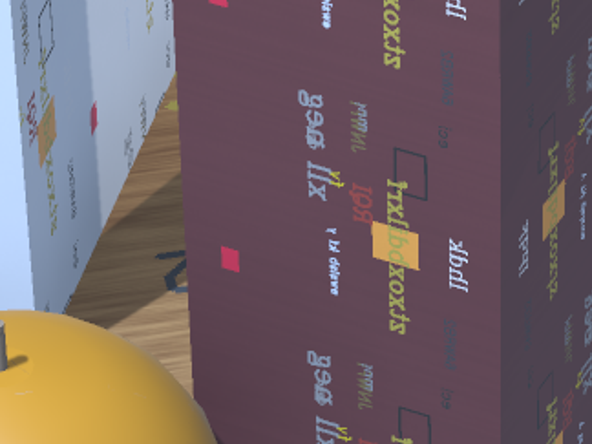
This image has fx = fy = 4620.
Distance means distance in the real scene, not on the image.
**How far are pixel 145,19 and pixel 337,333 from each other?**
Straight line: 7.1 inches.

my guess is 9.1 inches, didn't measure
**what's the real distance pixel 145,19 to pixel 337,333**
It comes to 7.1 inches.

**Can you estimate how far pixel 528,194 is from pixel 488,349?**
Roughly 1.2 inches in a straight line.

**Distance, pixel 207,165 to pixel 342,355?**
My estimate is 1.8 inches.

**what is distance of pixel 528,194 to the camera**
It's 32.8 inches away.

